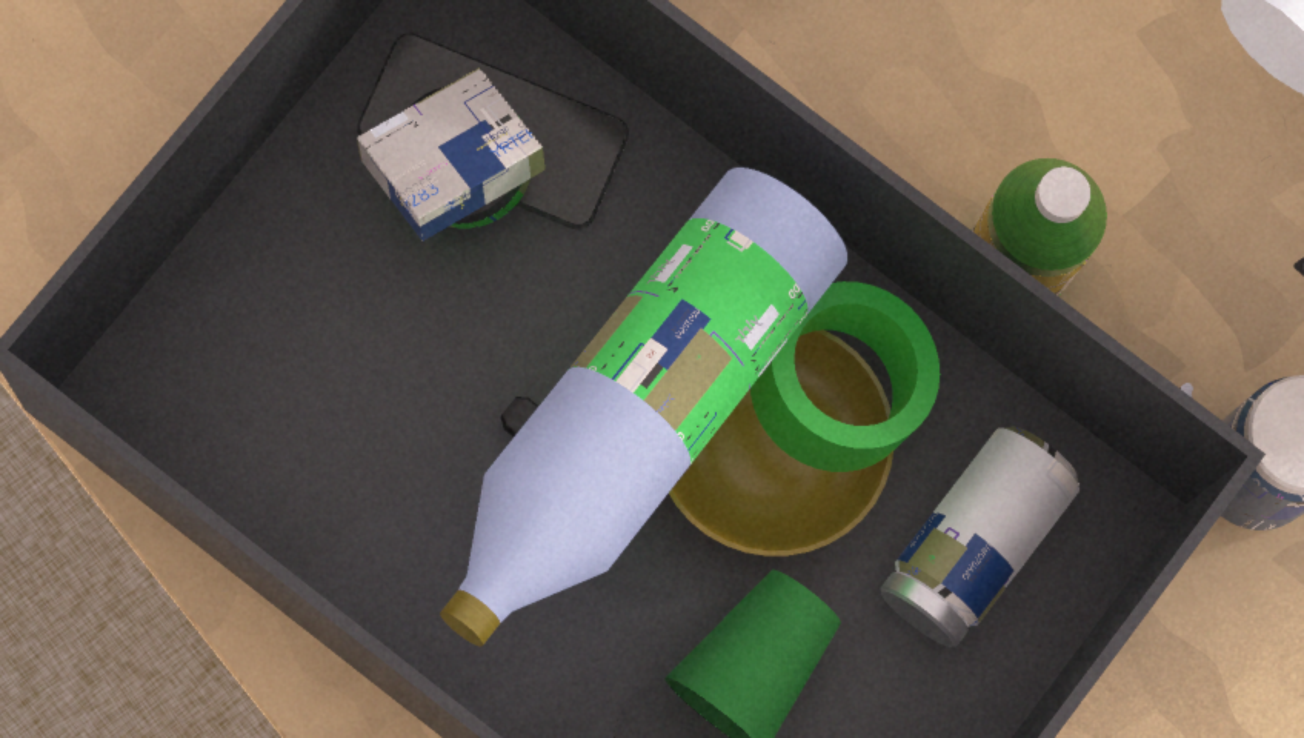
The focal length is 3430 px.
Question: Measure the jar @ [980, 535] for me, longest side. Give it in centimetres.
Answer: 14 cm

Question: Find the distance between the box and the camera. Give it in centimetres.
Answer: 203 cm

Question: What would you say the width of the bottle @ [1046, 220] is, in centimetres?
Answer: 7 cm

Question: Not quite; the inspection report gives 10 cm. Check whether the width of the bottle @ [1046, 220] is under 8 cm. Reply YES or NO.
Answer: NO

